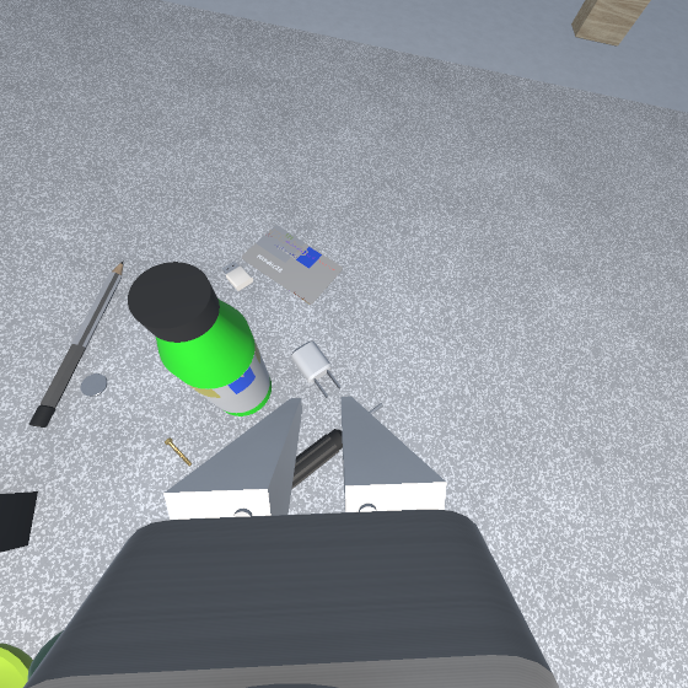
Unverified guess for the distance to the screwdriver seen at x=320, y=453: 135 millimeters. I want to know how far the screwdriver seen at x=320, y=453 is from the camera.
approx. 223 millimeters
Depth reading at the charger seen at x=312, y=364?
approx. 244 millimeters
